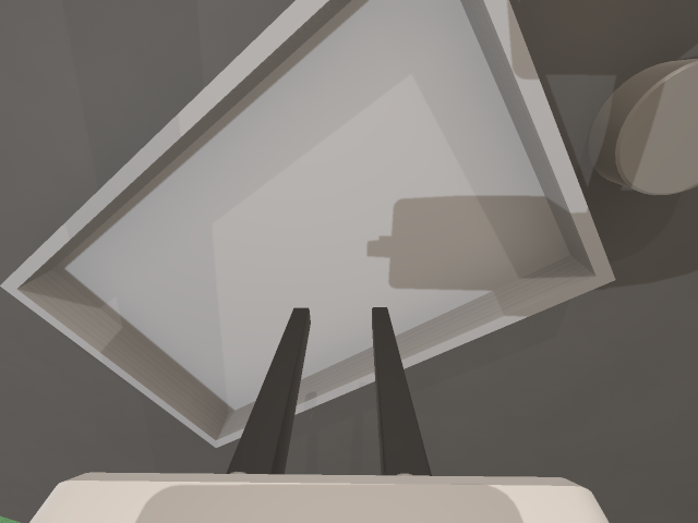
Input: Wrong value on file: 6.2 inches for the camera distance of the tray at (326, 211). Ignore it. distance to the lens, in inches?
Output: 7.4
